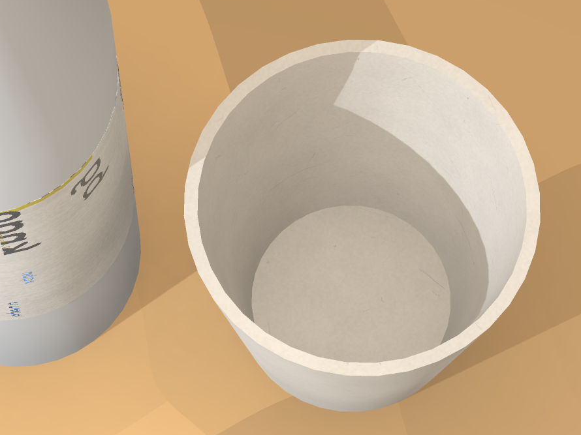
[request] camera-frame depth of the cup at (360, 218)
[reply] 659 millimetres.
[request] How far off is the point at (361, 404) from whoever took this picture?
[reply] 630 millimetres.
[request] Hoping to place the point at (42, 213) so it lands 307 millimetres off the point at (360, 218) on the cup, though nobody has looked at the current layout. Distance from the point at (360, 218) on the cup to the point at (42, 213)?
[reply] 128 millimetres.
